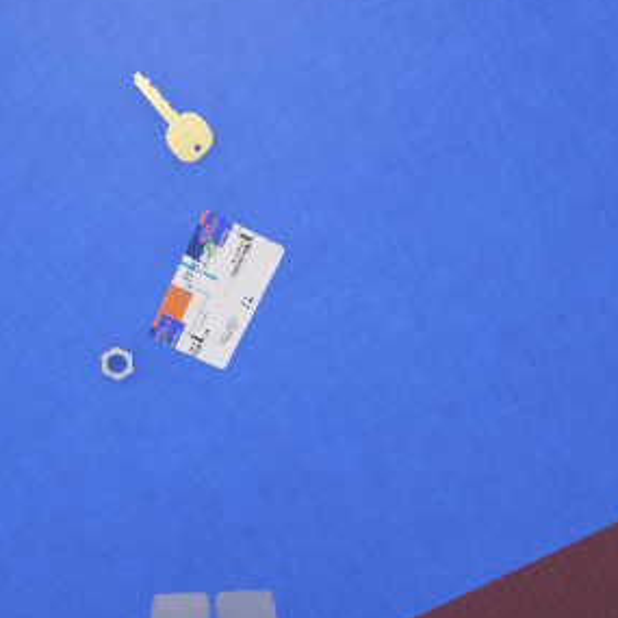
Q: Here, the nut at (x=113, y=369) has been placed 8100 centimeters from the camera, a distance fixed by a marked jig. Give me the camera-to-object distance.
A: It looks closer to 34 centimeters, so I'd double-check that 8100 centimeters.
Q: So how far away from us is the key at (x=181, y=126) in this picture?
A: Around 31.9 centimeters.
